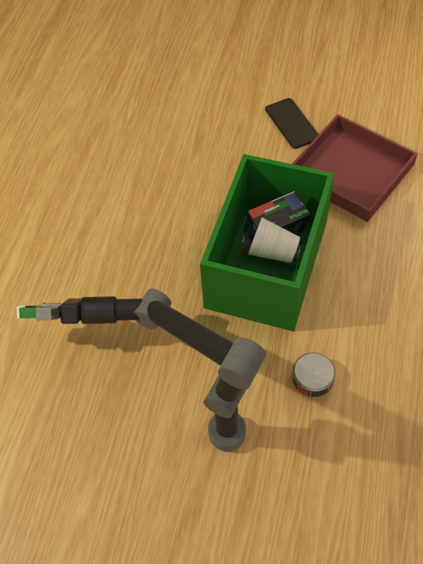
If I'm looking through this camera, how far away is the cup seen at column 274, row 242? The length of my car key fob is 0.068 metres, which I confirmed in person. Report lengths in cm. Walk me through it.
Physical span ≈ 8.9 cm
Edge pixels: (254, 235), (296, 250)
Apparent span = sqrt((296 - 254)^2 + (250 - 235)^2) = 45 px
Focal length ≈ 750 px
Depth = focal length * physical span / apparent span = 750 * 8.9 / 45 = 148.3 cm
